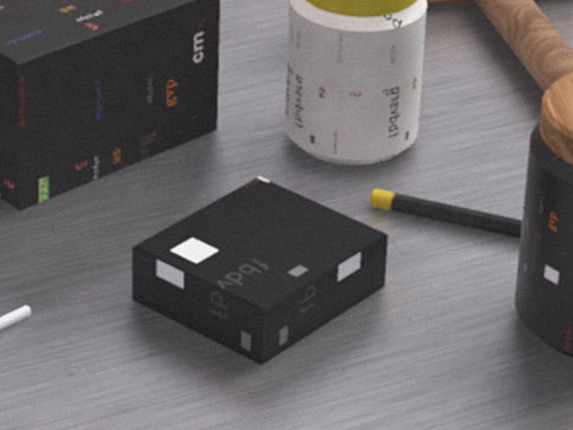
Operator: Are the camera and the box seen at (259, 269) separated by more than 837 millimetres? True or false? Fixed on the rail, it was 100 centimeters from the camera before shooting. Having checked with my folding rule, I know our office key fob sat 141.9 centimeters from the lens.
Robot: True
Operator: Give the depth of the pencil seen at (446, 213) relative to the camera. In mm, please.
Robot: About 1087 millimetres
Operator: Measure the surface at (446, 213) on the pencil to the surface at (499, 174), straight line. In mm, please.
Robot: About 55 millimetres
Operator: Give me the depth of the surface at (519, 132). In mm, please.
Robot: About 1167 millimetres
